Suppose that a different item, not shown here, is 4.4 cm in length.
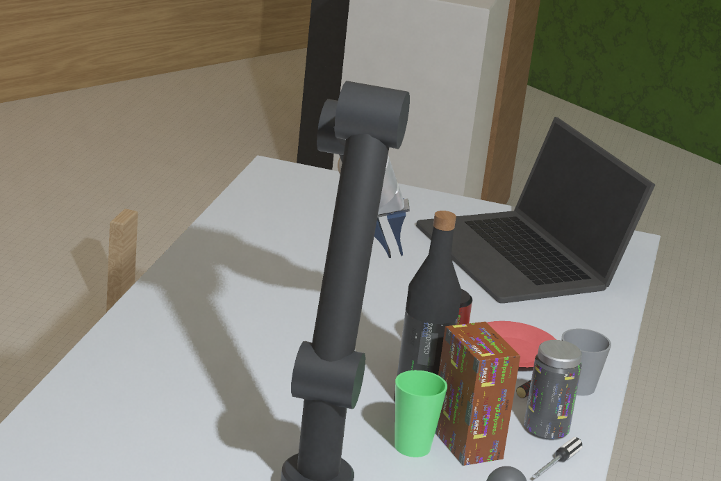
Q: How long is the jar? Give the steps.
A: Distance from the camera ≈ 218.7 cm
Endpoints: (544, 438), (562, 341)
Size in the image = sqrt((562 - 544)^2 + (438 - 341)^2) = 99 px
Focal length ≈ 1540 px
Physical size = distance from the camera * size in the image / focal length = 218.7 * 99 / 1540 = 14.1 cm
